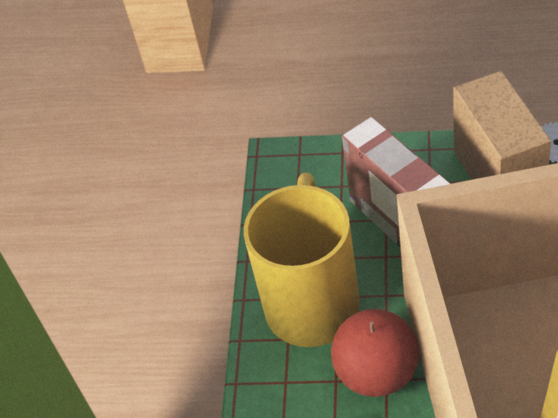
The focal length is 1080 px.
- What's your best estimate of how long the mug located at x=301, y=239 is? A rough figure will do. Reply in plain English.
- The span of the mug located at x=301, y=239 along its longest direction is 0.12 m.
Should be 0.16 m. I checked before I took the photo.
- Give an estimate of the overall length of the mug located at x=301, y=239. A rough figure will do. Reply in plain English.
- The true length of the mug located at x=301, y=239, not its pixel size, is 0.16 m.
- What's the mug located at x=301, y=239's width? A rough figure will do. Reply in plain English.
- The mug located at x=301, y=239 measures 0.09 m across.
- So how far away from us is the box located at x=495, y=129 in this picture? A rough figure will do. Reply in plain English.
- The depth of the box located at x=495, y=129 is 1.07 m.
